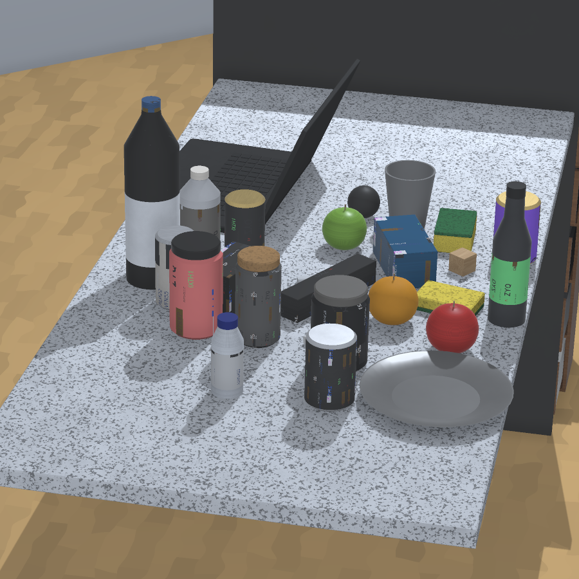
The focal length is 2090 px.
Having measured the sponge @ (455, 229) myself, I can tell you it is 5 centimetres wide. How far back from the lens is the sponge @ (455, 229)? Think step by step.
Physical size = 5.0 cm (as stated)
Edge pixels: (435, 229), (474, 232)
Size in pixels = √((474 − 435)² + (232 − 229)²) = 39 px
Distance = focal length × physical size ÷ size in pixels = 2090 × 5.0 ÷ 39 = 267.9 cm
